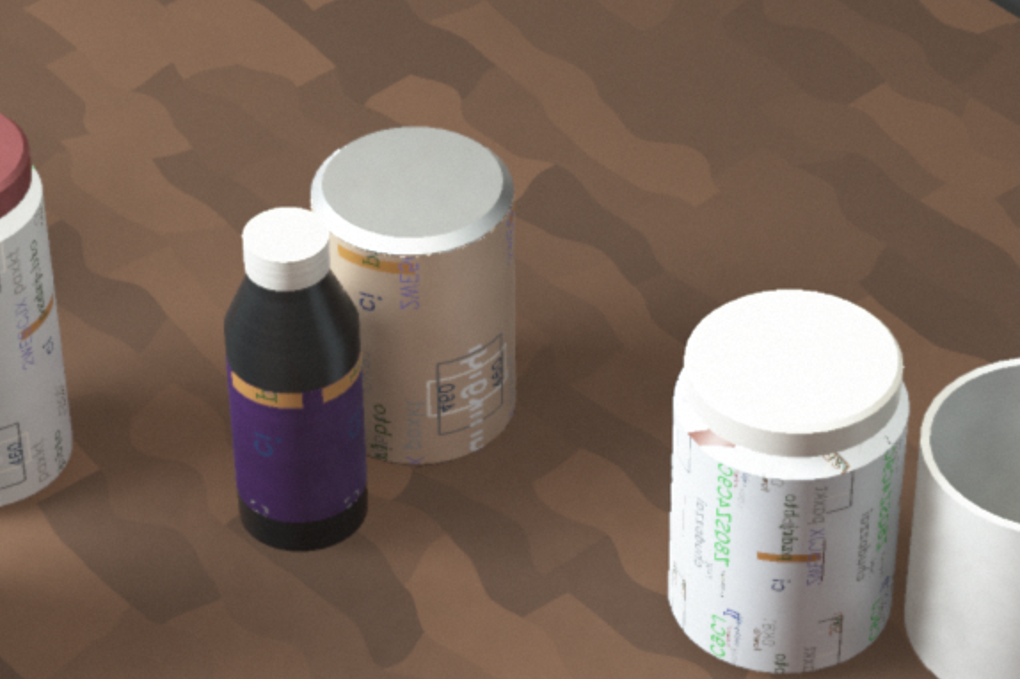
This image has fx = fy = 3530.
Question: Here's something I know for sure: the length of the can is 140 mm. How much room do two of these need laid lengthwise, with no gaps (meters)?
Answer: 0.28 metres

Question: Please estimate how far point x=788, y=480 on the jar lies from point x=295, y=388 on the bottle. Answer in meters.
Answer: 0.202 metres

